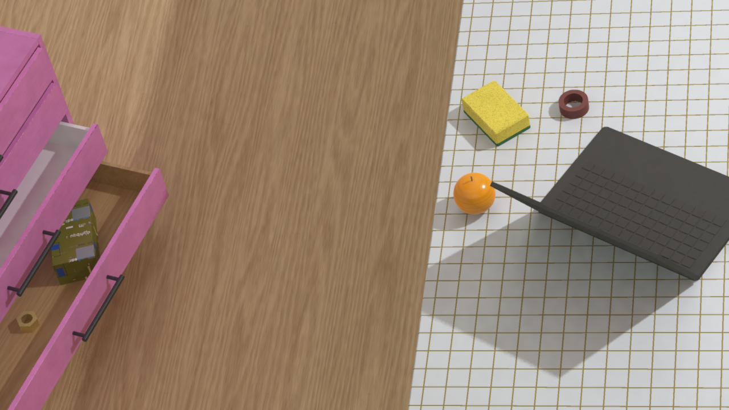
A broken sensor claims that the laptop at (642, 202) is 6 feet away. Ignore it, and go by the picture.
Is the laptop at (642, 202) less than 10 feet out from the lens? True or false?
false
